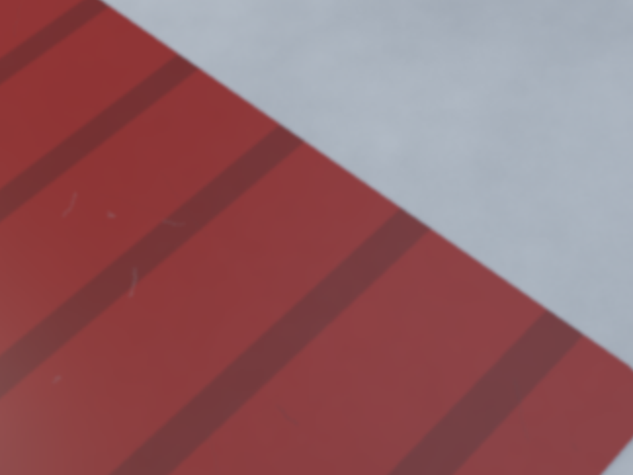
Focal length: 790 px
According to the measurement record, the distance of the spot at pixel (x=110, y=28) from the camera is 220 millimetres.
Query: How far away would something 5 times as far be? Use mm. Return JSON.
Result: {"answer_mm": 1100}
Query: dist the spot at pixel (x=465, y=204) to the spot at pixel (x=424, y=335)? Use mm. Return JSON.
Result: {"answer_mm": 34}
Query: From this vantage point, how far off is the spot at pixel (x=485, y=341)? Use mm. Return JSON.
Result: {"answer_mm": 158}
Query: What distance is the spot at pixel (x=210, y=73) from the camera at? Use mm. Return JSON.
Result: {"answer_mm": 208}
